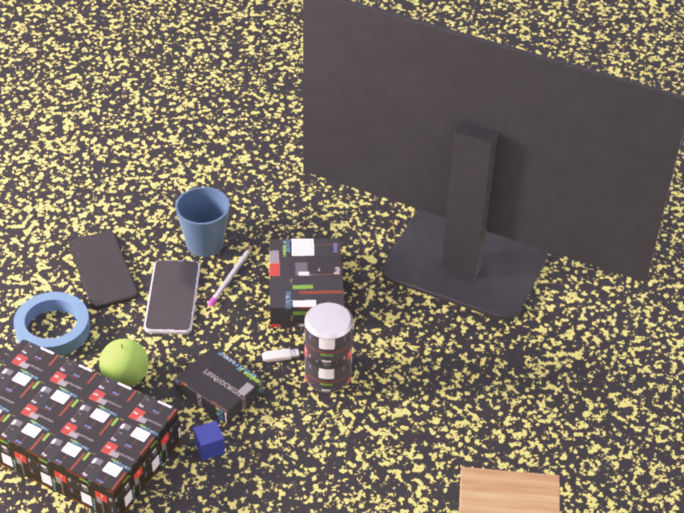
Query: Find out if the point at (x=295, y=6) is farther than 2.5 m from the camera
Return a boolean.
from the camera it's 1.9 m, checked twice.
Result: false
